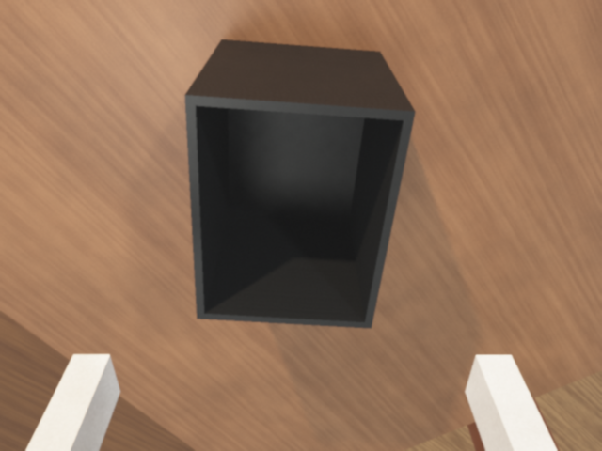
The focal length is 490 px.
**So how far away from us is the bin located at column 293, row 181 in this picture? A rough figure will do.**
26 cm

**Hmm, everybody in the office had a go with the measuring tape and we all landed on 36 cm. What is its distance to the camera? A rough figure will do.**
36 cm

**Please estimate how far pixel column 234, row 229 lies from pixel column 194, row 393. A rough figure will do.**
22 cm

